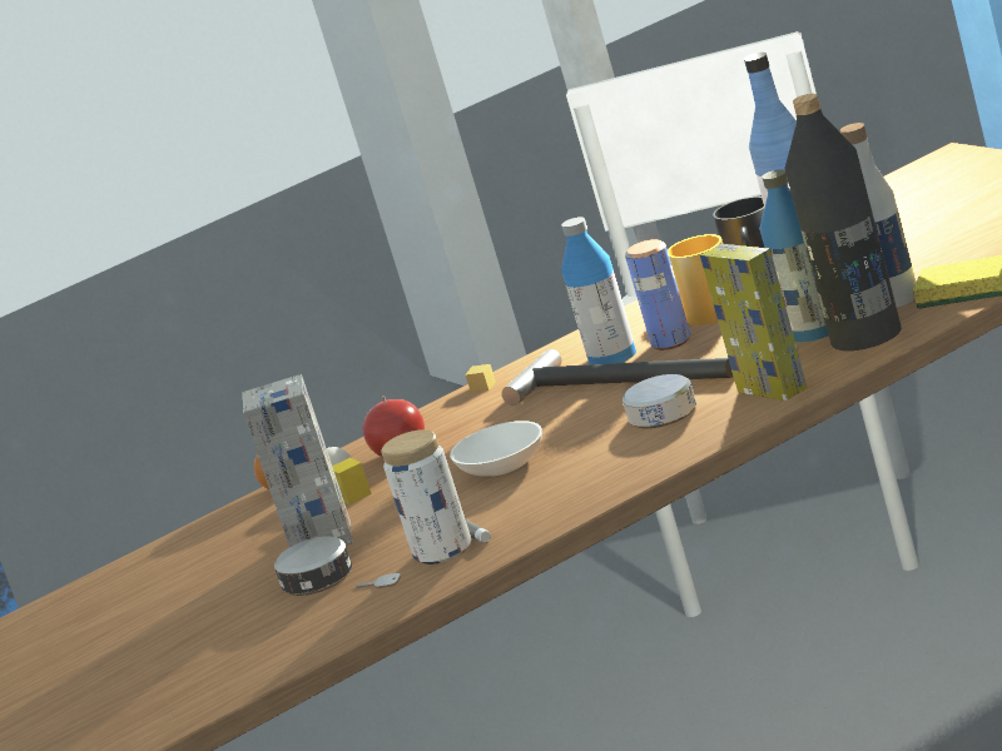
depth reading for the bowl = 3.53 m.
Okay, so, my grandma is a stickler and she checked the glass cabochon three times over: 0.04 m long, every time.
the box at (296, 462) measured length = 0.19 m.
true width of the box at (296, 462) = 0.08 m.
